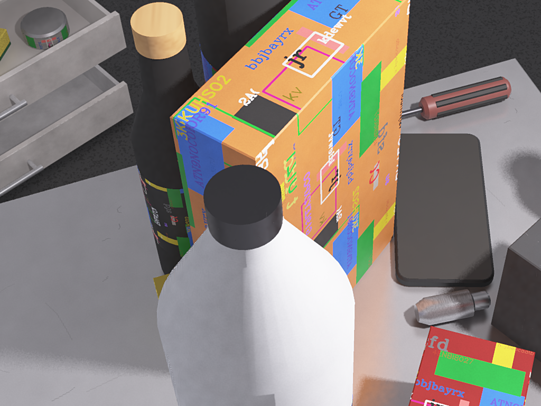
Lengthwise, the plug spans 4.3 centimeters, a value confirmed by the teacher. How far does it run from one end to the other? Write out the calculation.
Physical size = 4.3 cm (your figure)
So the length is 4.3 cm.
